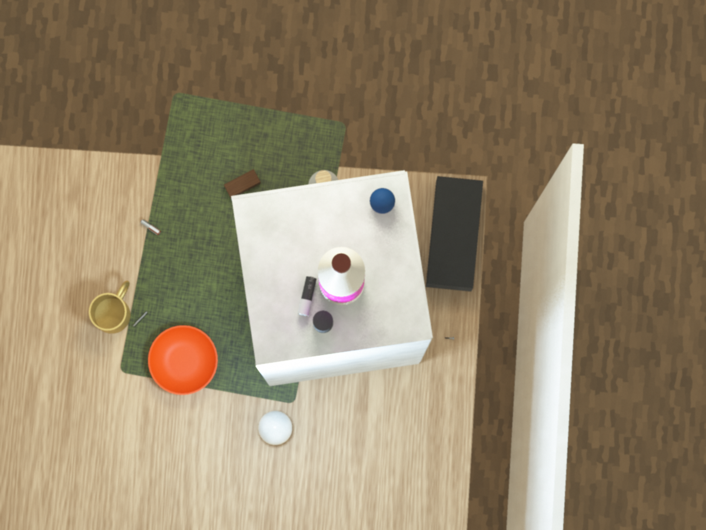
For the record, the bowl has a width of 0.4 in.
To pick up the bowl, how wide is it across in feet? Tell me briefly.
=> 0.4 in can't be right. It looks like about 0.4 feet.
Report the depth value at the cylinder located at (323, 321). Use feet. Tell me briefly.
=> About 11.7 feet.
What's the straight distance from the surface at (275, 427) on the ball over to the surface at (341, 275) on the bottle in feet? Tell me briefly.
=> Roughly 2.8 feet.
